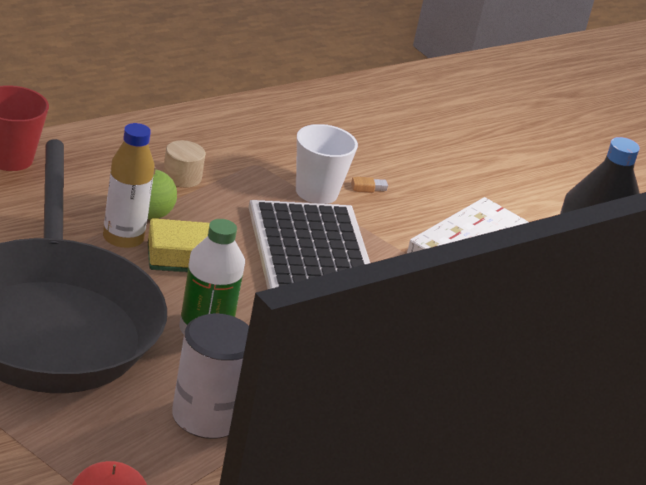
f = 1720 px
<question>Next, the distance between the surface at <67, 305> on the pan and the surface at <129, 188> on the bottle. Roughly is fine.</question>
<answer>16 cm</answer>
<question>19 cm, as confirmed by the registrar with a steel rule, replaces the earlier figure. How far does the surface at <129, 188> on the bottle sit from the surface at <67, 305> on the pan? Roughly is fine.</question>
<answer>19 cm</answer>
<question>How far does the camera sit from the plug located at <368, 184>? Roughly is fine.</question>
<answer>260 cm</answer>
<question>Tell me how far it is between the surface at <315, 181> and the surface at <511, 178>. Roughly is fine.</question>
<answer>36 cm</answer>
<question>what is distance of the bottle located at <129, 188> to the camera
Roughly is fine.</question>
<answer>232 cm</answer>
